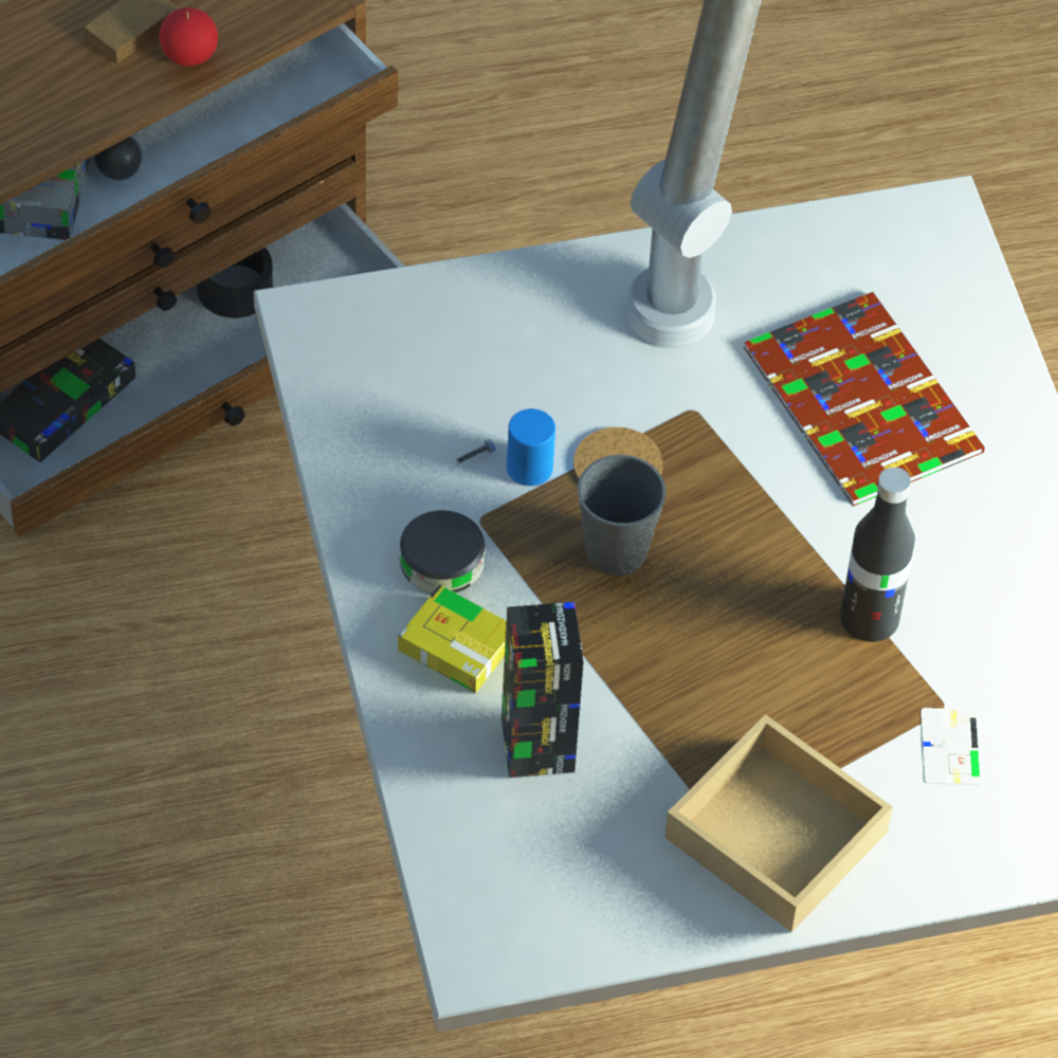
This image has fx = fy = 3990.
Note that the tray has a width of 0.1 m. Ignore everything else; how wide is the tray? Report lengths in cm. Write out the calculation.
Real span: about 10.0 cm (from the question)
Answer: 10.0 cm
